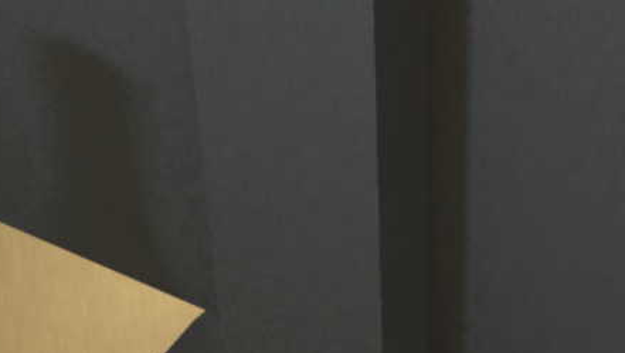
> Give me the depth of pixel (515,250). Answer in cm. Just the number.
52.8
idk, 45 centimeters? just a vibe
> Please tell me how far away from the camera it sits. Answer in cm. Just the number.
52.8
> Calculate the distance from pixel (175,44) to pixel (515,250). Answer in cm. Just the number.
11.1
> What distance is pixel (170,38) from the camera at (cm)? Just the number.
55.1
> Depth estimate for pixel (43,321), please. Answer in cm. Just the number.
76.5
